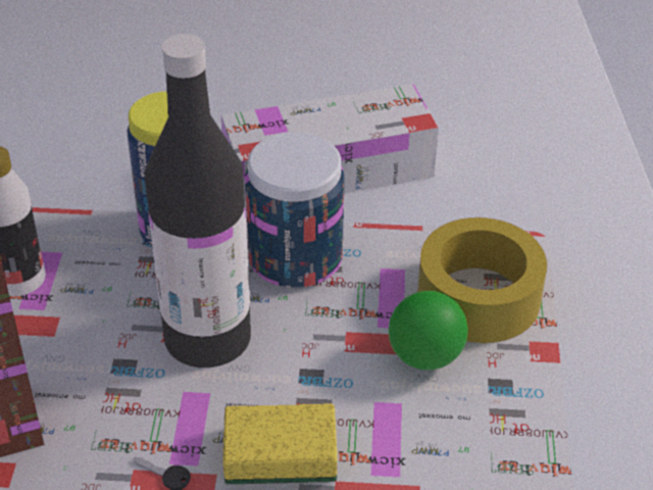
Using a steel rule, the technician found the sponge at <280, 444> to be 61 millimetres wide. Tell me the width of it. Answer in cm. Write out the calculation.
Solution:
Actual span ≈ 6.1 cm (given)
So the width is 6.1 cm.
